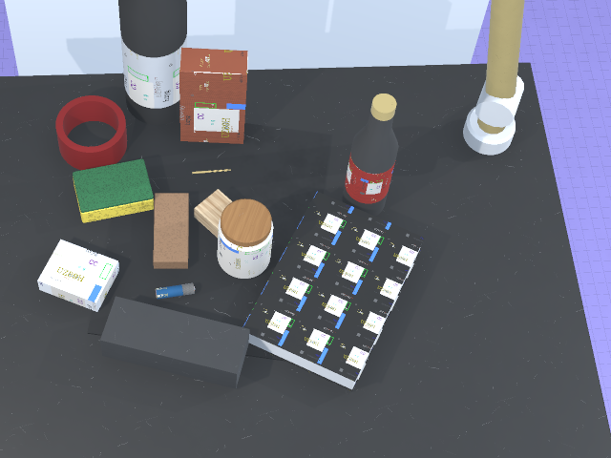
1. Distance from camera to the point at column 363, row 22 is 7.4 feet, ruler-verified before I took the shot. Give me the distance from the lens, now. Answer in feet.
7.4
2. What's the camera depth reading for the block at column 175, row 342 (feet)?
5.4
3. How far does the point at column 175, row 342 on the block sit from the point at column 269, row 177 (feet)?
1
